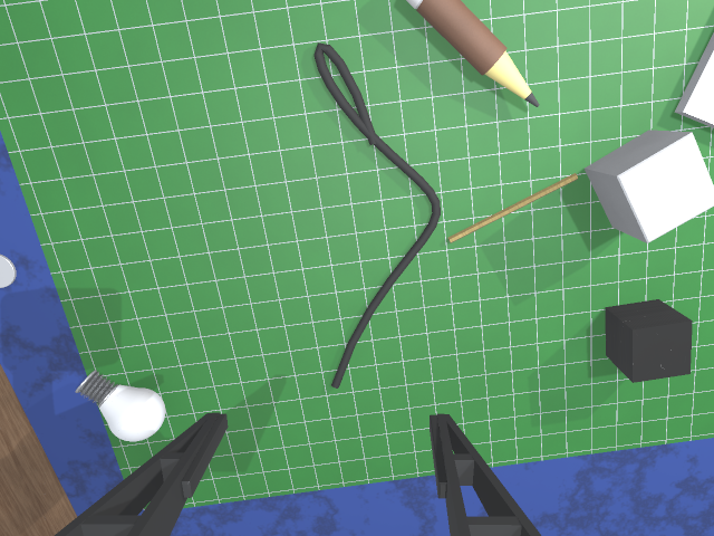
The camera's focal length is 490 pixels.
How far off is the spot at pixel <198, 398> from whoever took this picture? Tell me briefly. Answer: In camera coordinates, the spot at pixel <198, 398> has a depth of 33 centimetres.
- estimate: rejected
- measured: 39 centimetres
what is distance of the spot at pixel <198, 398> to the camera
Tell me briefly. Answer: The spot at pixel <198, 398> sits 39 centimetres from the camera.
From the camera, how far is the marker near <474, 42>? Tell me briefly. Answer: The range from the camera to the marker near <474, 42> is 29 centimetres.
